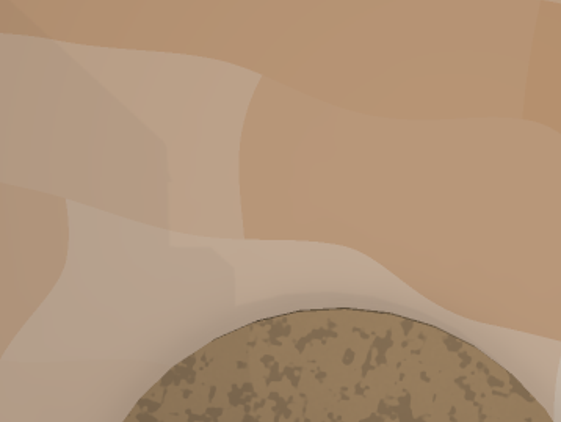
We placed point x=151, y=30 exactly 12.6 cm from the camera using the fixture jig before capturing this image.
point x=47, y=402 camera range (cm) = 12.5
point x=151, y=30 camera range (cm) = 12.6
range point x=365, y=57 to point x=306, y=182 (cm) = 2.3
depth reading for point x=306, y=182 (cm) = 12.2
